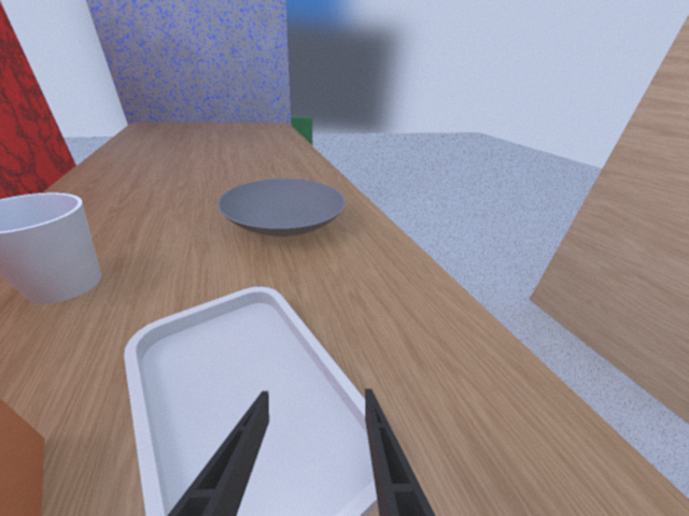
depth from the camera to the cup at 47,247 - 252 millimetres
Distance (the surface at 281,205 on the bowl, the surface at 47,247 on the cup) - 295 millimetres
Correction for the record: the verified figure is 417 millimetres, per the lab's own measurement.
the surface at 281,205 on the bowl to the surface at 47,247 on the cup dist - 417 millimetres
